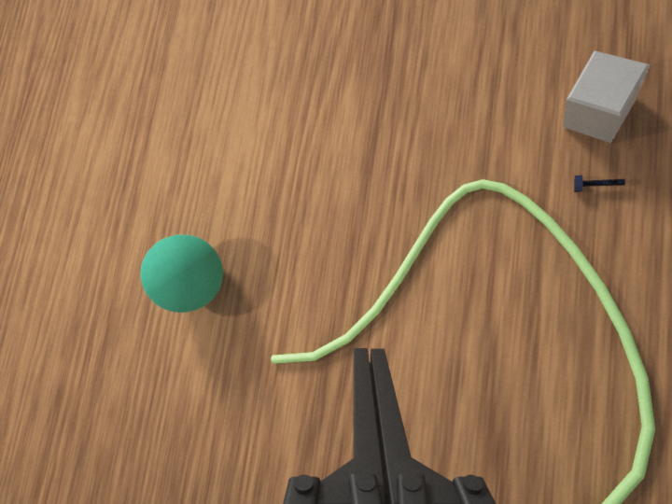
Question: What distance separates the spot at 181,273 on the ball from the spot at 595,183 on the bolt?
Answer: 26.1 centimetres

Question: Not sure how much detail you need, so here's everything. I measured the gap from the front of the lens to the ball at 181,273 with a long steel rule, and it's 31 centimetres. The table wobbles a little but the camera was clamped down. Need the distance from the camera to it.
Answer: 31 centimetres

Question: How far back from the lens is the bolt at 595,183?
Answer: 26.3 centimetres

